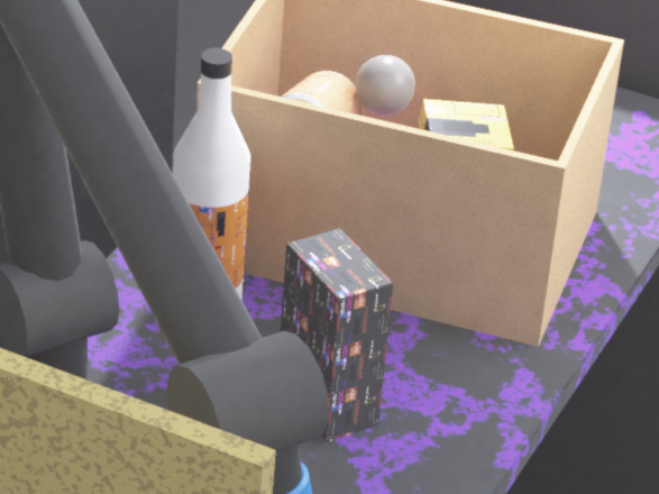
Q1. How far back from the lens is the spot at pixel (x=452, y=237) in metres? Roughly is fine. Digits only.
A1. 2.6

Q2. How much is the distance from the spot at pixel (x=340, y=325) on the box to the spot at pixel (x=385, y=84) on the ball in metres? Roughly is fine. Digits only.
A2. 0.4

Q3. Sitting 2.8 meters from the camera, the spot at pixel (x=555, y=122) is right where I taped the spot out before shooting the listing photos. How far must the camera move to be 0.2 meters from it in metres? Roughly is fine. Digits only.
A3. 2.6

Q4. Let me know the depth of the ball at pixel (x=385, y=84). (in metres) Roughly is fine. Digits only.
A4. 2.7

